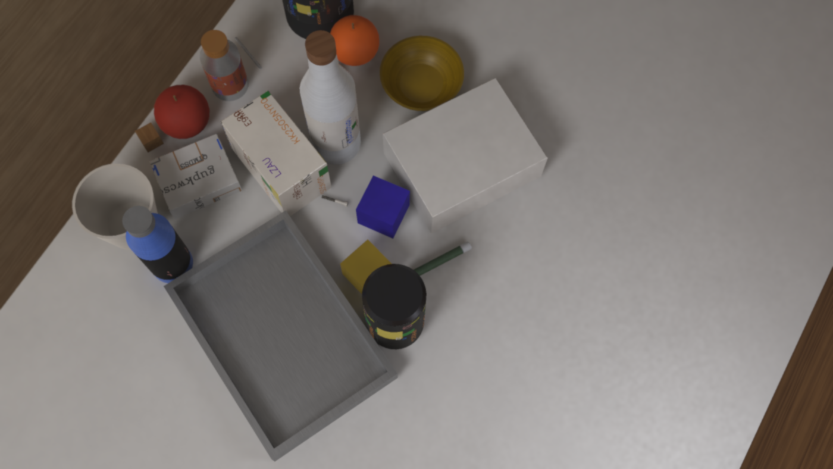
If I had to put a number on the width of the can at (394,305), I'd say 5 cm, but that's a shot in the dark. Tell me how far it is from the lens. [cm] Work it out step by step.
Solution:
True size ≈ 6.2 cm
Edge pixels: (363, 306), (425, 306)
Size in pixels = 425 - 363 = 62 px
Focal length ≈ 930 px
Distance = focal length × true size / size in pixels = 930 × 6.2 / 62 = 93.0 cm
